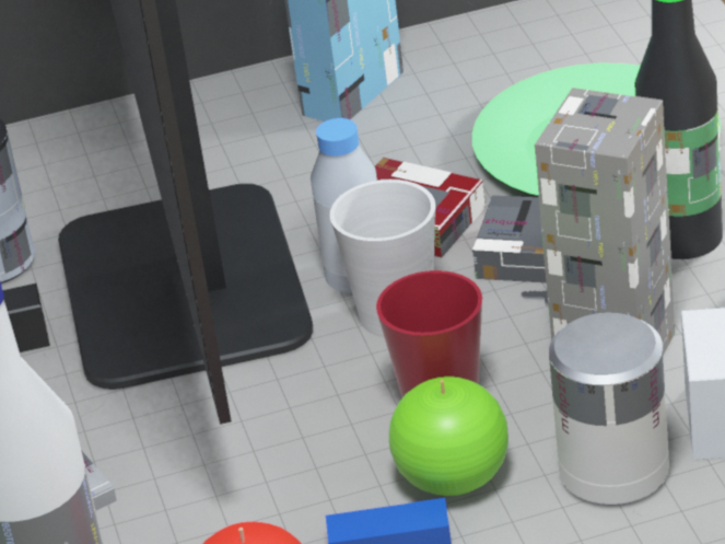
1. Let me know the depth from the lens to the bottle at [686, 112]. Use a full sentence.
Relative to the camera, the bottle at [686, 112] sits at a depth of 1.84 m.
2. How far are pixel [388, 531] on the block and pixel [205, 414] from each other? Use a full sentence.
Measured point to point, pixel [388, 531] on the block and pixel [205, 414] are 0.21 m apart.
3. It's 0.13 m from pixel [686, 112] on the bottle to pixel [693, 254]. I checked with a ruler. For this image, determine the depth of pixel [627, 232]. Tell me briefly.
Along the camera's viewing axis, pixel [627, 232] is 1.76 m out.
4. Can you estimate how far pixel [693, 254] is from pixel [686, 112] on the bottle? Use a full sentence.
The vector from pixel [686, 112] on the bottle to pixel [693, 254] has a length of 0.13 m.
